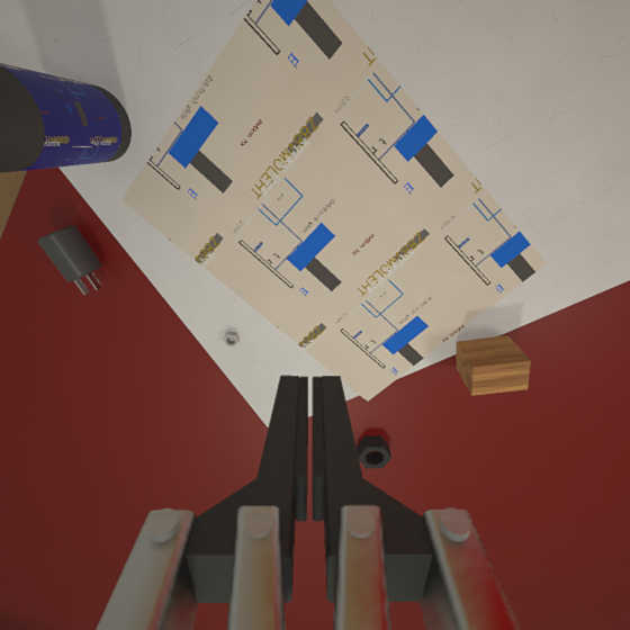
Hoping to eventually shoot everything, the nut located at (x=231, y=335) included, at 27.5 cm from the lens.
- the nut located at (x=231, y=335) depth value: 34.6 cm
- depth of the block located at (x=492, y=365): 30.7 cm
